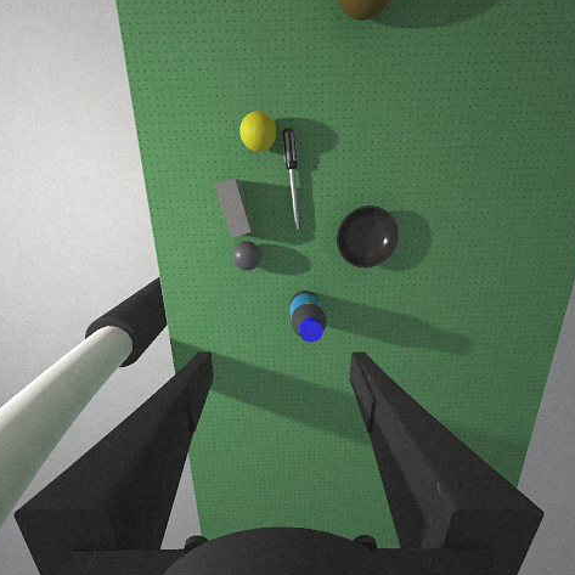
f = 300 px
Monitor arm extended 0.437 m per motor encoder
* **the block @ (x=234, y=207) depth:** 0.404 m
